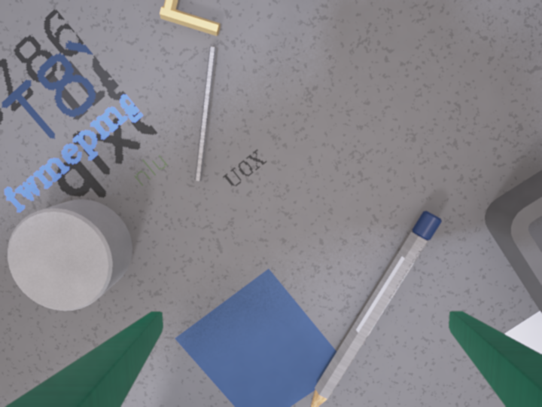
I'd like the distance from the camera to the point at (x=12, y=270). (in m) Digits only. 0.18
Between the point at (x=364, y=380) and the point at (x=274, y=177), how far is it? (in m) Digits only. 0.119
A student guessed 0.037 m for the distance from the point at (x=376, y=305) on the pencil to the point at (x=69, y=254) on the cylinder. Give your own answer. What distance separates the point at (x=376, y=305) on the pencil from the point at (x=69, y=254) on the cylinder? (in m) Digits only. 0.146
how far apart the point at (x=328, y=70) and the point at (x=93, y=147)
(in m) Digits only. 0.119
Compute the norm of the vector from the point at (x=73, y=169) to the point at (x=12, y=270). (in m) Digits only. 0.054
